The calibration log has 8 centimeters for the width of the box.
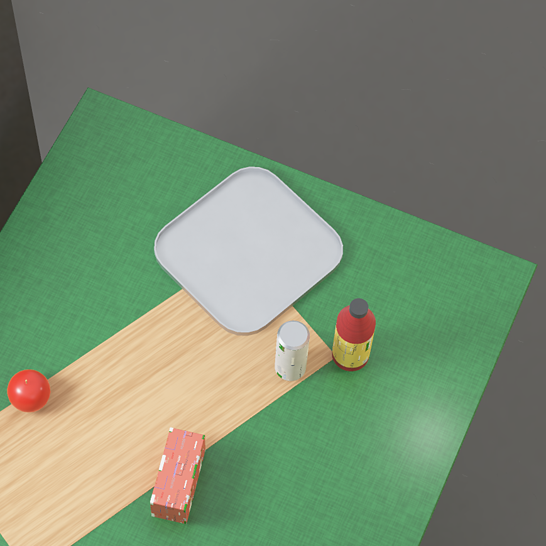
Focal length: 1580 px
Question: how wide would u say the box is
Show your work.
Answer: True size = 8.0 cm (from the question)
So the width is 8.0 cm.
